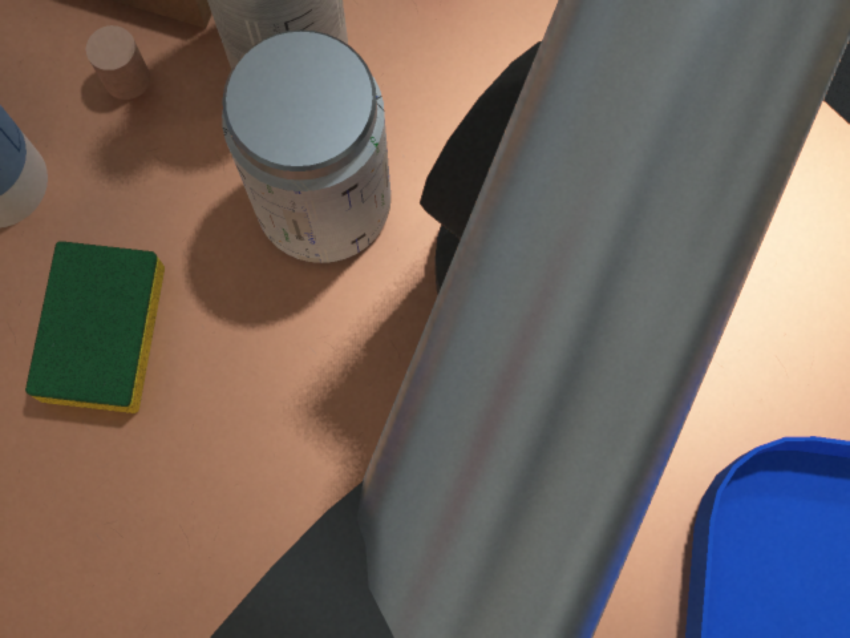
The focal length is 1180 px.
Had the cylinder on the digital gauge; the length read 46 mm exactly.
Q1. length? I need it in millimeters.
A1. 46 mm

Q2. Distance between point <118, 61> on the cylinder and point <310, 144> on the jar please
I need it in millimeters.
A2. 186 mm

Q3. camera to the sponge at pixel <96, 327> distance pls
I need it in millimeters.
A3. 660 mm

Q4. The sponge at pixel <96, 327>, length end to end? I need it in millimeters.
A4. 92 mm

